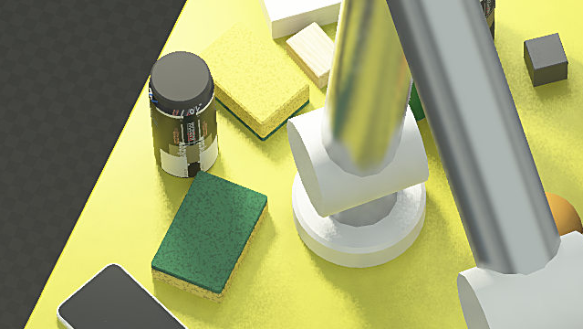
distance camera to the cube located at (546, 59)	494 centimetres
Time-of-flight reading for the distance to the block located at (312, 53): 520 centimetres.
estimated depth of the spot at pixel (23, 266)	617 centimetres
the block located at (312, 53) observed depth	520 centimetres
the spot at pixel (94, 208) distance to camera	515 centimetres
